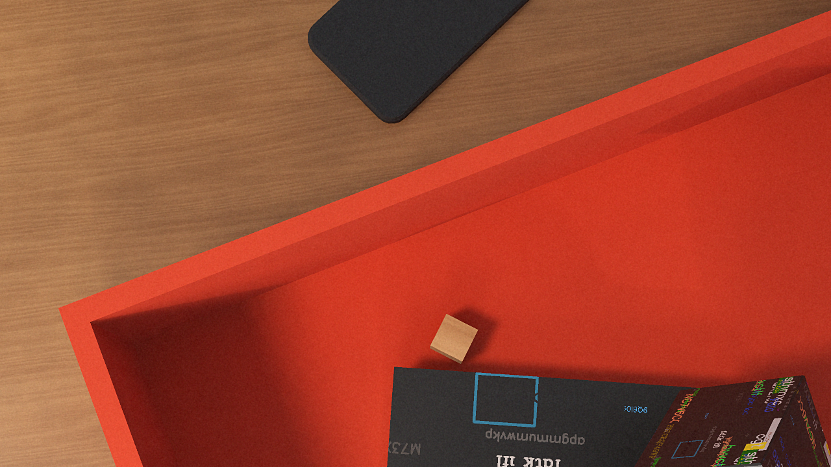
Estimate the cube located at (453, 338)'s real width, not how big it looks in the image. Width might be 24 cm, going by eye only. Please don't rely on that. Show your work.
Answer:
Distance ≈ 79.6 cm
Opposite edges: (437, 331), (469, 346)
Apparent size = √((469 - 437)² + (346 - 331)²) = 35 px
Focal length ≈ 1590 px
True size = distance × apparent size / focal length = 79.6 × 35 / 1590 = 1.8 cm
